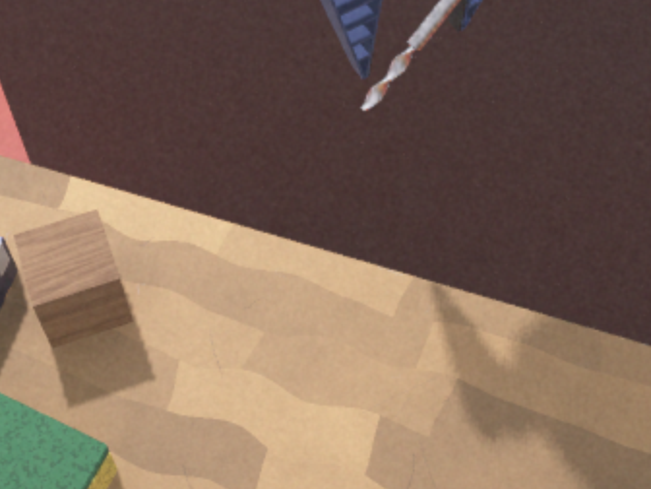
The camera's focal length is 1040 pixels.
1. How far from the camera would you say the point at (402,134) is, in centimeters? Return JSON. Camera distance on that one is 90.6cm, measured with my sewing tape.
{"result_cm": 90.6}
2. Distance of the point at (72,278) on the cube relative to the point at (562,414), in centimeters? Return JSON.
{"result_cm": 26.9}
